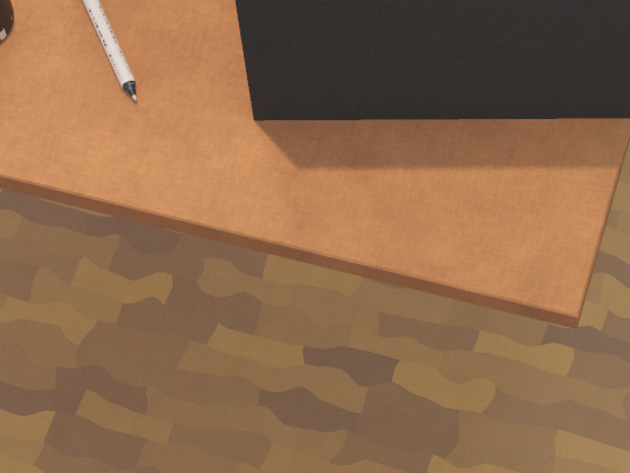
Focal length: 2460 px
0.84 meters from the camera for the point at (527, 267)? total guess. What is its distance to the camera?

2.39 meters.

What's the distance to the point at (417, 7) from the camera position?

2.29 meters.

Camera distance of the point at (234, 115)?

2.48 meters.

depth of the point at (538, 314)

2.38 meters.

